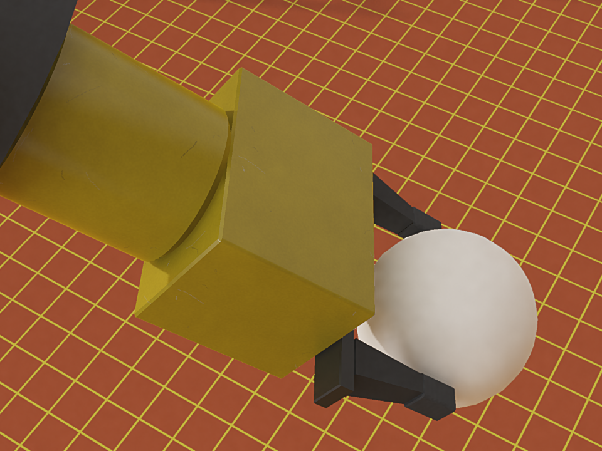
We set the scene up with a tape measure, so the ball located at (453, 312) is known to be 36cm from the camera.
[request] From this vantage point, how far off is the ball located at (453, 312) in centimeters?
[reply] 36cm
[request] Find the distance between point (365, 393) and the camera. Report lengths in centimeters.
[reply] 34.7cm
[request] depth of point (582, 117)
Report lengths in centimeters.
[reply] 79.1cm
